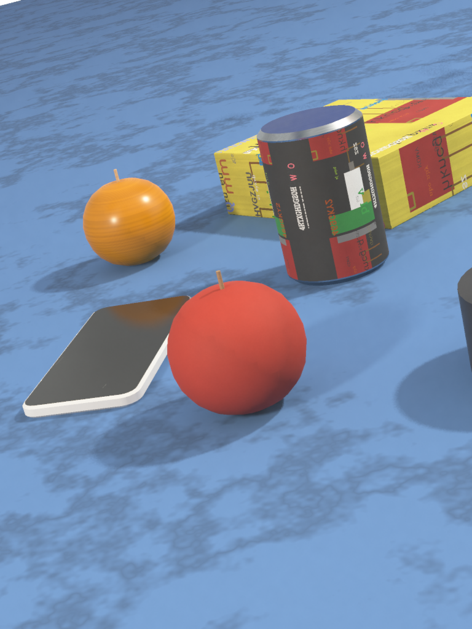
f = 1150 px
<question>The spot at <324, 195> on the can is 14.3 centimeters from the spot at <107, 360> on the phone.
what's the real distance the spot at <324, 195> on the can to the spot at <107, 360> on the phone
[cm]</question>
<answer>14.3 centimeters</answer>
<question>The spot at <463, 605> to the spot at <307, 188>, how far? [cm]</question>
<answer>30.5 centimeters</answer>
